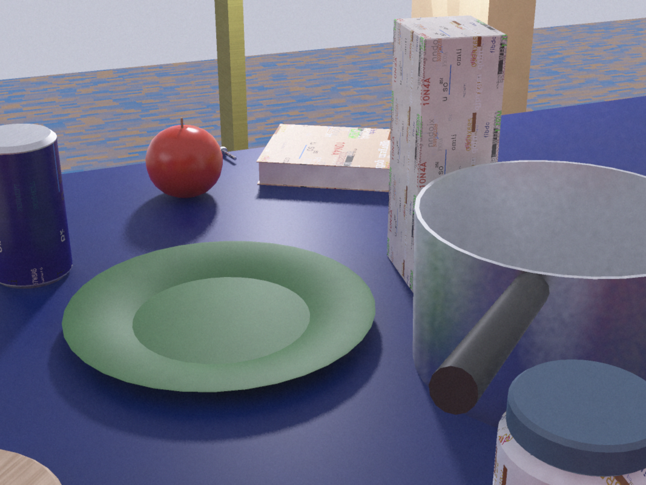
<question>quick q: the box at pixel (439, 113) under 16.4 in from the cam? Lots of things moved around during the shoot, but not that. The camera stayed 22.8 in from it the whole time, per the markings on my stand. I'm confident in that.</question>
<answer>nope</answer>
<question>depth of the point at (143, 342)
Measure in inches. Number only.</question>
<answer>22.3</answer>
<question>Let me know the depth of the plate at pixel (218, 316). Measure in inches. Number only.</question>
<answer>23.4</answer>
